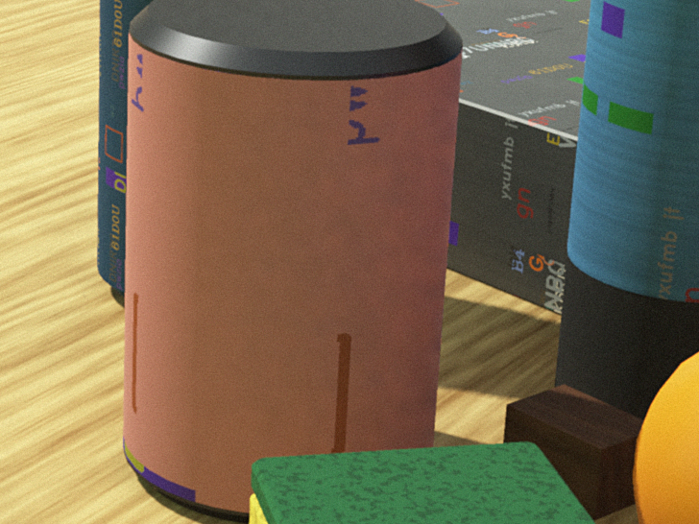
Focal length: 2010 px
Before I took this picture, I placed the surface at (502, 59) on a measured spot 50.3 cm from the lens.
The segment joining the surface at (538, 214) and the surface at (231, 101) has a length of 14.4 cm.
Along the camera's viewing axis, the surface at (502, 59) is 50.3 cm out.
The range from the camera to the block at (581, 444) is 36.2 cm.
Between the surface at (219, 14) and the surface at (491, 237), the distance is 13.9 cm.
